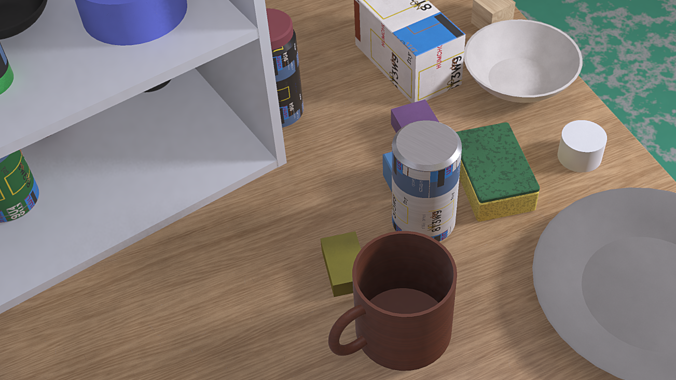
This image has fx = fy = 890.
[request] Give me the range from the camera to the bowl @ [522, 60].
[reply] 1081 mm
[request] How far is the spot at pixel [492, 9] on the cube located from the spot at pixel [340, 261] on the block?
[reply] 411 mm
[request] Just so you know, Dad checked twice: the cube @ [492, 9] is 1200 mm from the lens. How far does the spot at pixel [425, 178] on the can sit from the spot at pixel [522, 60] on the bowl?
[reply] 356 mm
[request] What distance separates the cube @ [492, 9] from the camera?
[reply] 1200 mm
